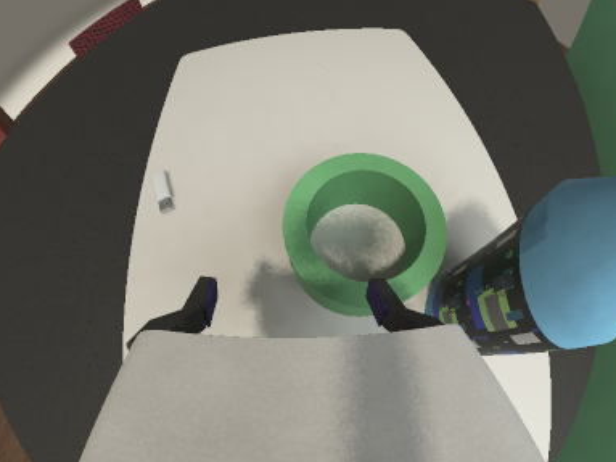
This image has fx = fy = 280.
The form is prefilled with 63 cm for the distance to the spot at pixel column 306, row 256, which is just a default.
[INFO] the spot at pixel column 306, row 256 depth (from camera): 16 cm
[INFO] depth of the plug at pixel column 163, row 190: 22.9 cm
